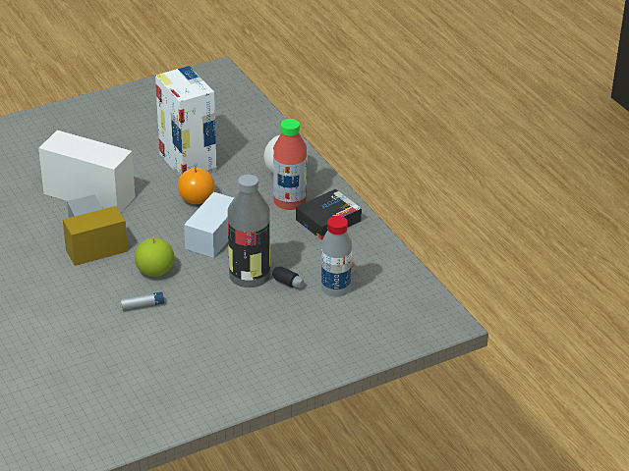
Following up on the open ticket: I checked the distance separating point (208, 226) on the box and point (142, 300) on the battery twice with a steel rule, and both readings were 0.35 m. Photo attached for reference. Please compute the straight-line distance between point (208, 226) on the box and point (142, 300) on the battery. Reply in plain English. A straight line from point (208, 226) on the box to point (142, 300) on the battery would be 0.35 m long.
